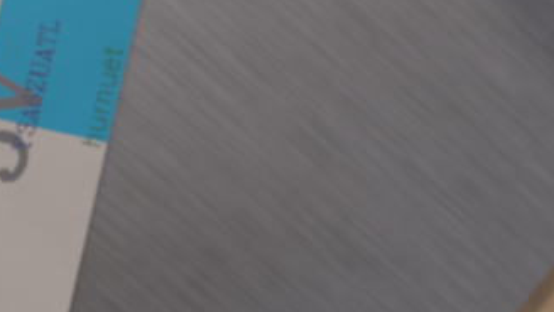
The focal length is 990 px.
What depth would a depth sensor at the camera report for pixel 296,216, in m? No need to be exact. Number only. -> 0.17
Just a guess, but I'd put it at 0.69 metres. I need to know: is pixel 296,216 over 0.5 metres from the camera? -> no
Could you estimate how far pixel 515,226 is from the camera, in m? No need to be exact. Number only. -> 0.18
